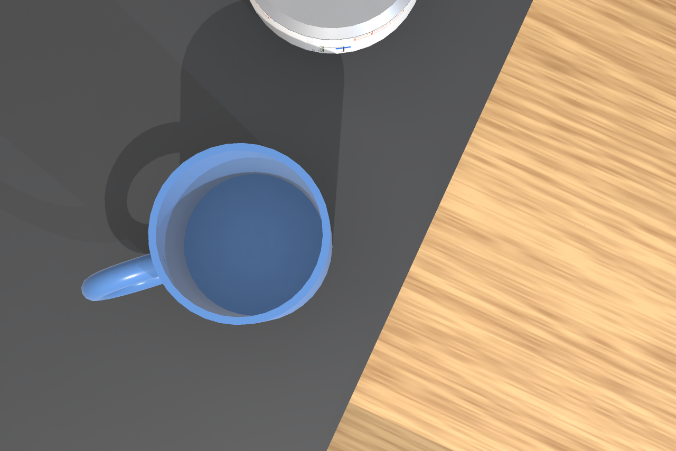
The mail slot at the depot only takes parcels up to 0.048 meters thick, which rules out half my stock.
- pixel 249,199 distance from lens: 0.497 meters.
